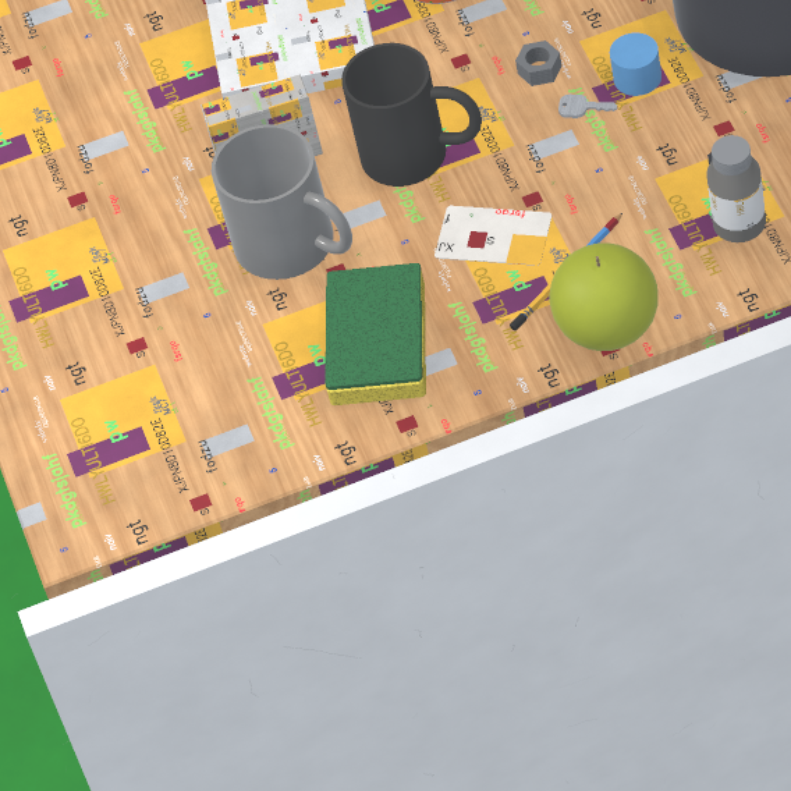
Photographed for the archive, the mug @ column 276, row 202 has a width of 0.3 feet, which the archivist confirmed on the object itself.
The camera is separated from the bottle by 10.3 feet.
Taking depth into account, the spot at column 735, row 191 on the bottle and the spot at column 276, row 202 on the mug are 1.3 feet apart.
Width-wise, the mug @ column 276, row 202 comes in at 0.3 feet.
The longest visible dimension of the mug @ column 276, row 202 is 0.4 feet.
